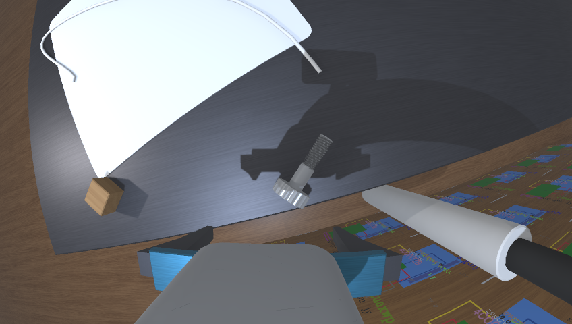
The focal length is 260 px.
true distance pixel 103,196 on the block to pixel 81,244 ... 12.2 cm.
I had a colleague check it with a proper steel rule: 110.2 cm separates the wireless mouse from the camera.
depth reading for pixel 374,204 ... 86.8 cm.
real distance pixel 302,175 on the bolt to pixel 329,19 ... 19.2 cm.
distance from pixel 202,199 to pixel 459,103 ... 34.3 cm.
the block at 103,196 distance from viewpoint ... 25.6 cm.
